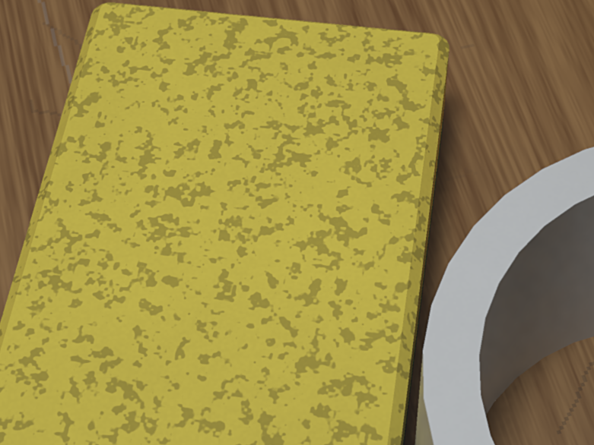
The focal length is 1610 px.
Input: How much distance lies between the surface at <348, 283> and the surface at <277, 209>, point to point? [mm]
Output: That's roughly 20 mm.
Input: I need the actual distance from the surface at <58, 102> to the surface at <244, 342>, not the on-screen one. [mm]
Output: The distance is about 88 mm.
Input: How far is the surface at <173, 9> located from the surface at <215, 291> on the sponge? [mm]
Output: My estimate is 65 mm.
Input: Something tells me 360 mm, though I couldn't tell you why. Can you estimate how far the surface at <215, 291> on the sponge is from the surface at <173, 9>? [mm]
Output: It's about 65 mm.
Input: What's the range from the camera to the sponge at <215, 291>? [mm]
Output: Approximately 269 mm.
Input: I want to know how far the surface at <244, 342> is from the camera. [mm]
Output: Approximately 264 mm.
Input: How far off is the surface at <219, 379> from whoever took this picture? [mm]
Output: I'd estimate 260 mm.
